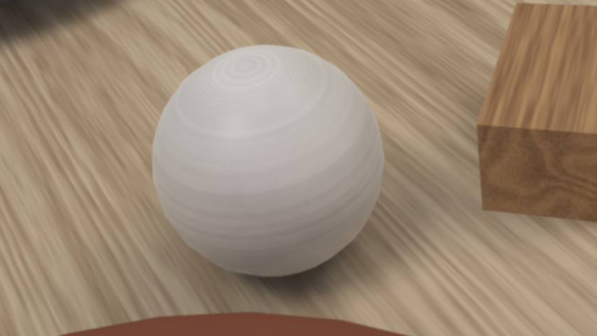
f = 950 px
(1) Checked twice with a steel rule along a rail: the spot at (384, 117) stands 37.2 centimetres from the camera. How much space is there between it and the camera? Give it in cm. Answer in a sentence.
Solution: The depth at the spot at (384, 117) is 37.2 centimetres.
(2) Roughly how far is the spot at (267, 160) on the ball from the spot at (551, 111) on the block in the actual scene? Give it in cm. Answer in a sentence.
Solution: The segment joining the spot at (267, 160) on the ball and the spot at (551, 111) on the block has a length of 9.5 centimetres.
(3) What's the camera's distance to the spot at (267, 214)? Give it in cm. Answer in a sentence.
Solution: Relative to the camera, the spot at (267, 214) sits at a depth of 27.1 centimetres.
